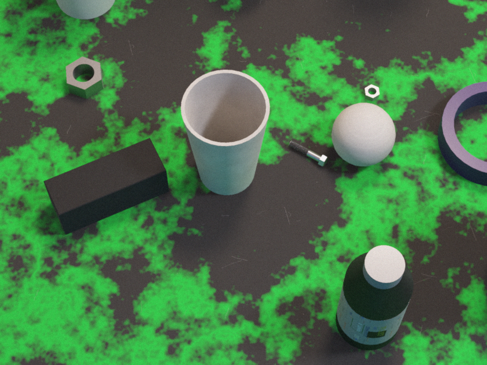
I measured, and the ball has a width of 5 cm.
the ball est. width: 5 cm.
